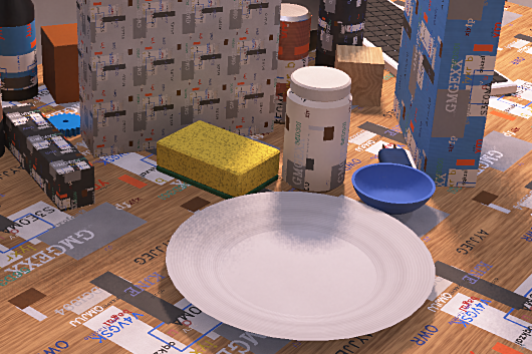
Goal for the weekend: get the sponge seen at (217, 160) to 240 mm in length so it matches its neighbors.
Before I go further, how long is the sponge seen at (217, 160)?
125 mm
